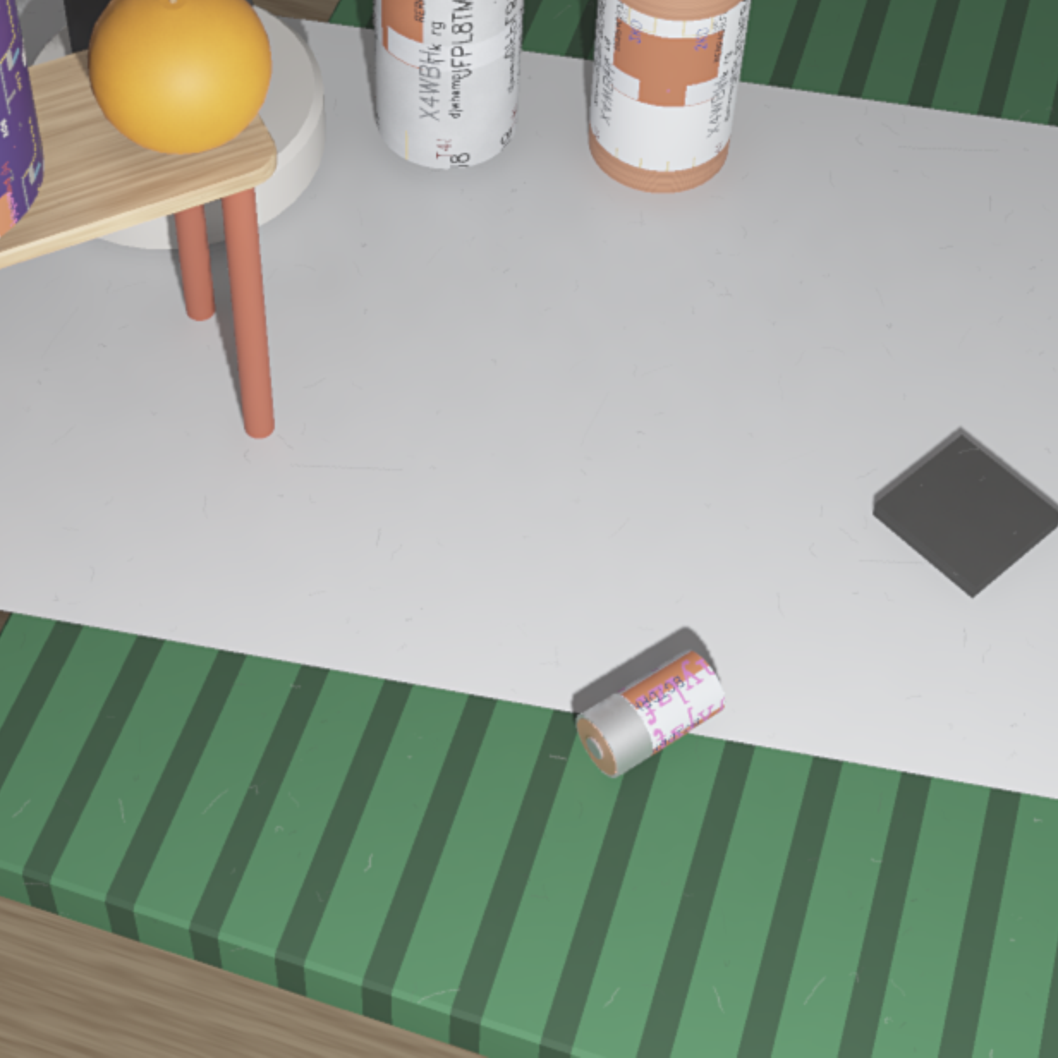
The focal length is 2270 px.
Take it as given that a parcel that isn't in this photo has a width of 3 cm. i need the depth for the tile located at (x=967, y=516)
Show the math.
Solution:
Real size ~ 5.3 cm
Edge pixels: (915, 471), (1019, 558)
Size in the image = sqrt((1019 - 915)**2 + (558 - 471)**2) = 136 px
Distance = focal length * real size / size in the image = 2270 * 5.3 / 136 = 88.5 cm
